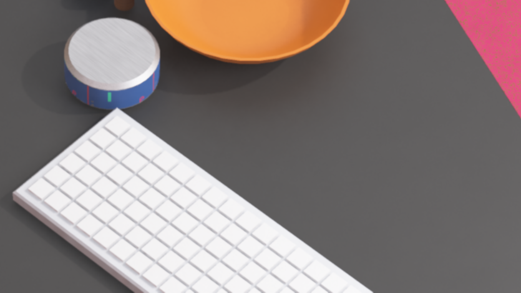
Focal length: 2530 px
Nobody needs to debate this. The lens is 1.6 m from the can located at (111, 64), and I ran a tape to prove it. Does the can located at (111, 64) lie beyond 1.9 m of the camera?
No.
